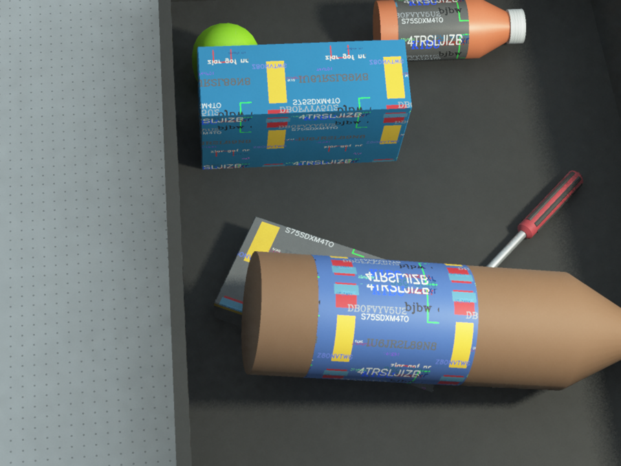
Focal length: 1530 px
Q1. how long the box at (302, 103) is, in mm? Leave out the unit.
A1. 164

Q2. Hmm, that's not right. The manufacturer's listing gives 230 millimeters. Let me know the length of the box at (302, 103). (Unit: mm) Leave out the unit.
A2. 230

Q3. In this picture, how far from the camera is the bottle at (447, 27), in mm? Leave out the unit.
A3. 1830

